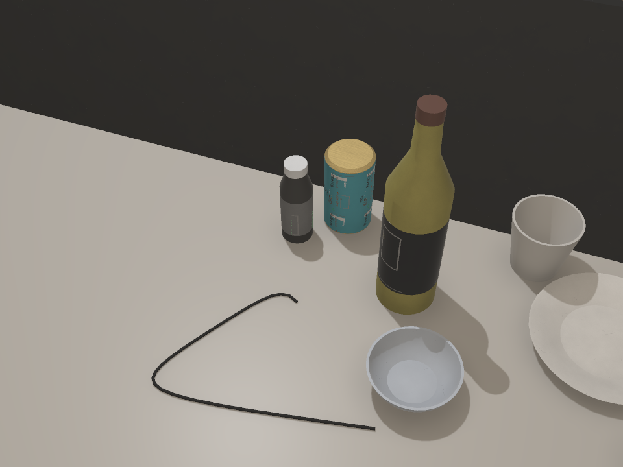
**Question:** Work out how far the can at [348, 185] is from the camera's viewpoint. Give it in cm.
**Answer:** approx. 95.2 centimetres

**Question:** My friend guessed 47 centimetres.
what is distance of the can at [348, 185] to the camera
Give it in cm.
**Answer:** approx. 95.2 centimetres

